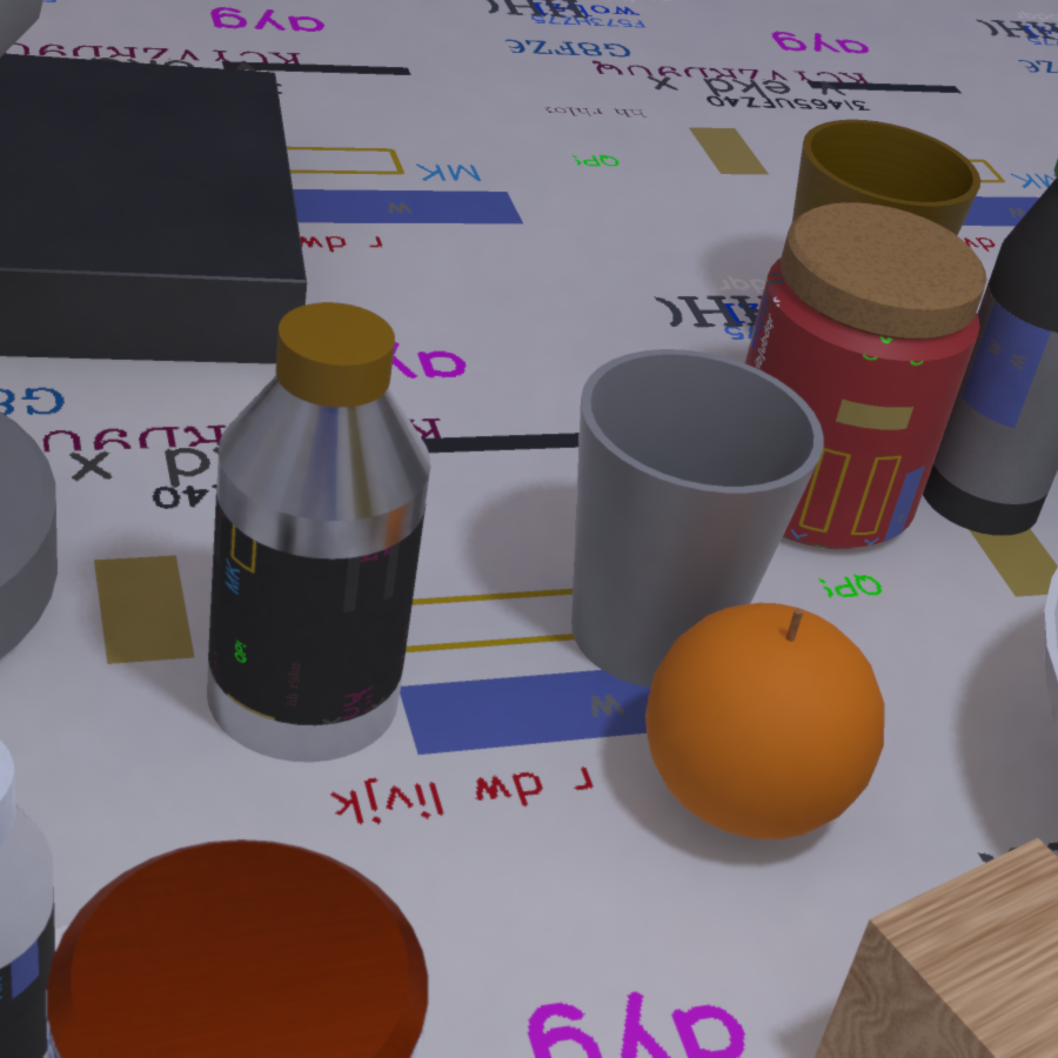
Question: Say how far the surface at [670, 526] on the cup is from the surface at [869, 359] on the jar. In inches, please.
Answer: 4.4 inches

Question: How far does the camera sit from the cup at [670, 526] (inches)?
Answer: 20.5 inches

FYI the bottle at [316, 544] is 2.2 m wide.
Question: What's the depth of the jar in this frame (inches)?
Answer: 23.2 inches

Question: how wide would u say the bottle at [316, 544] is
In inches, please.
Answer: About 2.2 inches, going by the photo. Is 2.2 m a typo?

